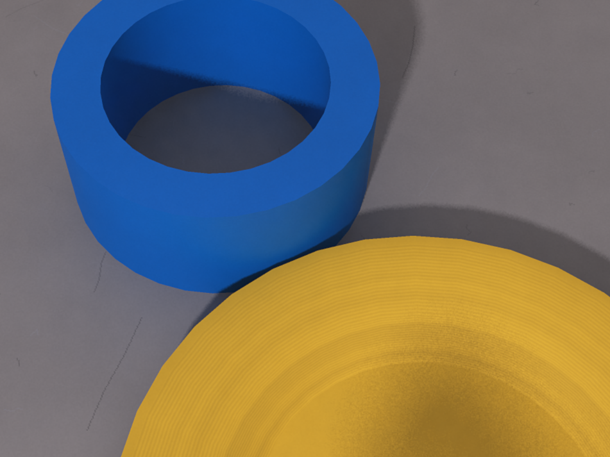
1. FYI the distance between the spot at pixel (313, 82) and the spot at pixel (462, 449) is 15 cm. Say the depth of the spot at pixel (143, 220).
34.3 cm
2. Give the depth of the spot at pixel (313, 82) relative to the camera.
39.7 cm
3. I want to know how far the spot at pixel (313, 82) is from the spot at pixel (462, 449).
15 cm
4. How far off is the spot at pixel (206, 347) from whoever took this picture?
34.8 cm
